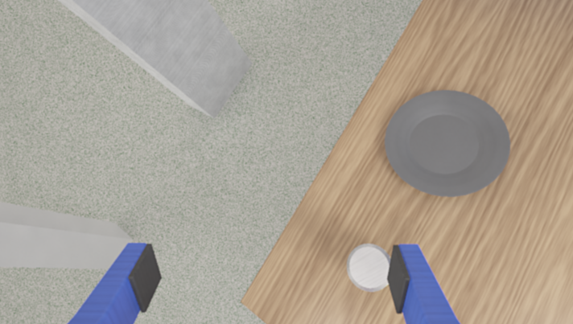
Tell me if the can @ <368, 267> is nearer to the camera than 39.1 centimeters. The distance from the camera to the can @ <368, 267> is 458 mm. no
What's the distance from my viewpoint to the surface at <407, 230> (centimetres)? 60.8 centimeters
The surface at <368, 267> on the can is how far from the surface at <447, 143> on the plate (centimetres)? 32.5 centimeters
